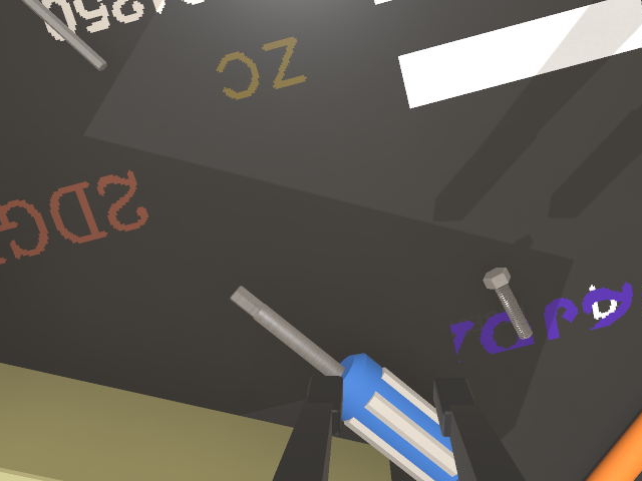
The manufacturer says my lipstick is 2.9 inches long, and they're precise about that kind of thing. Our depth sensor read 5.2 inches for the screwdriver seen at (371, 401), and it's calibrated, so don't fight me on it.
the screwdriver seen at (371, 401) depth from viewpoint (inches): 5.2
